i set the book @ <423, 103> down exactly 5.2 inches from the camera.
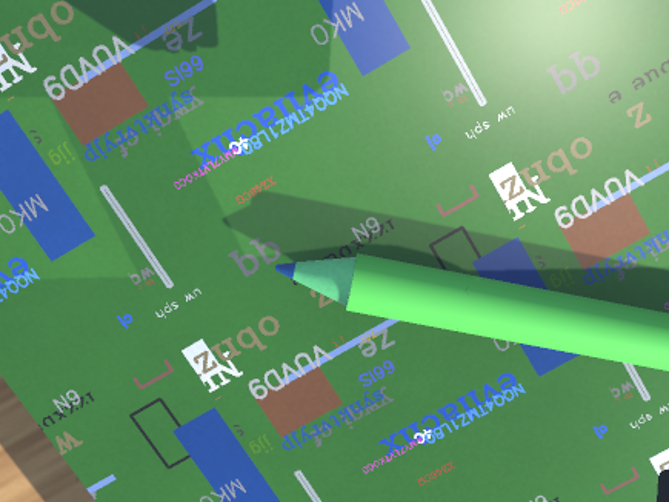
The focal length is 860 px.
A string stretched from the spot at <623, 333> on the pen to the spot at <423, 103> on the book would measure 1.9 inches.
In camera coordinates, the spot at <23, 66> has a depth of 5.2 inches.
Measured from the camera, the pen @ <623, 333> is 5.2 inches away.
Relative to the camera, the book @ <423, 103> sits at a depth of 5.2 inches.
